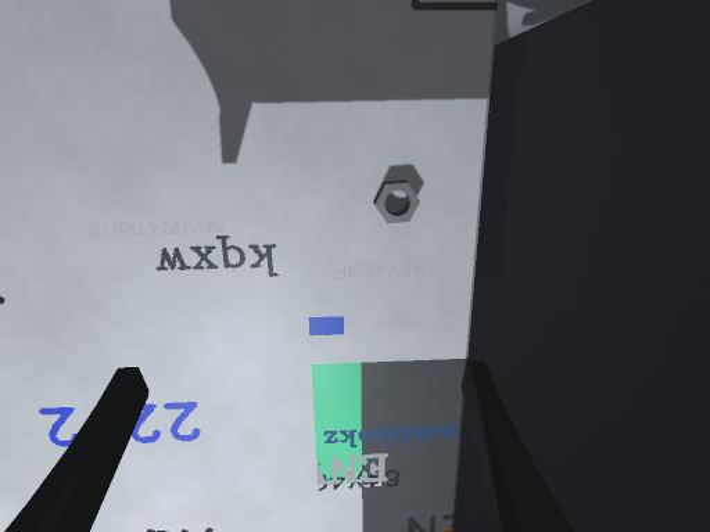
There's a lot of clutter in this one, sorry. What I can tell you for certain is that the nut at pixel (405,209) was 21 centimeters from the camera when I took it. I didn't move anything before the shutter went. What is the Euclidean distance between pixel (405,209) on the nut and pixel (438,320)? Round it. 7 centimeters.
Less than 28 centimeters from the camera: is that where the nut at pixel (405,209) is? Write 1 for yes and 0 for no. 1
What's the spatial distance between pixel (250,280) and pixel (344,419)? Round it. 10 centimeters.
